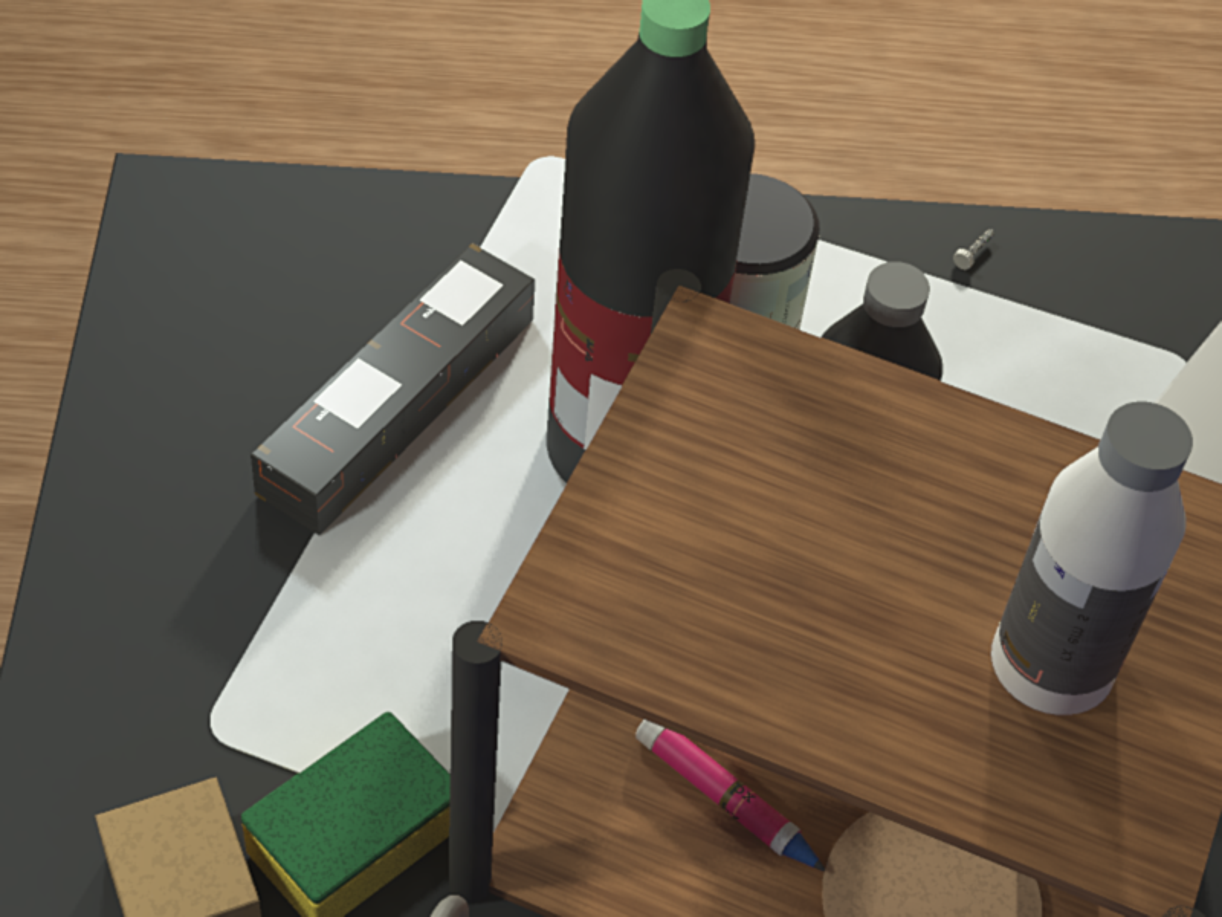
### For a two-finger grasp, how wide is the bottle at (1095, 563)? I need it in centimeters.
roughly 4.8 centimetres

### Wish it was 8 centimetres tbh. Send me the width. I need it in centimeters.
I'd estimate 4.8 centimetres.

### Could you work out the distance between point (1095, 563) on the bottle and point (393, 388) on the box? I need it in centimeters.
Close to 48.5 centimetres.

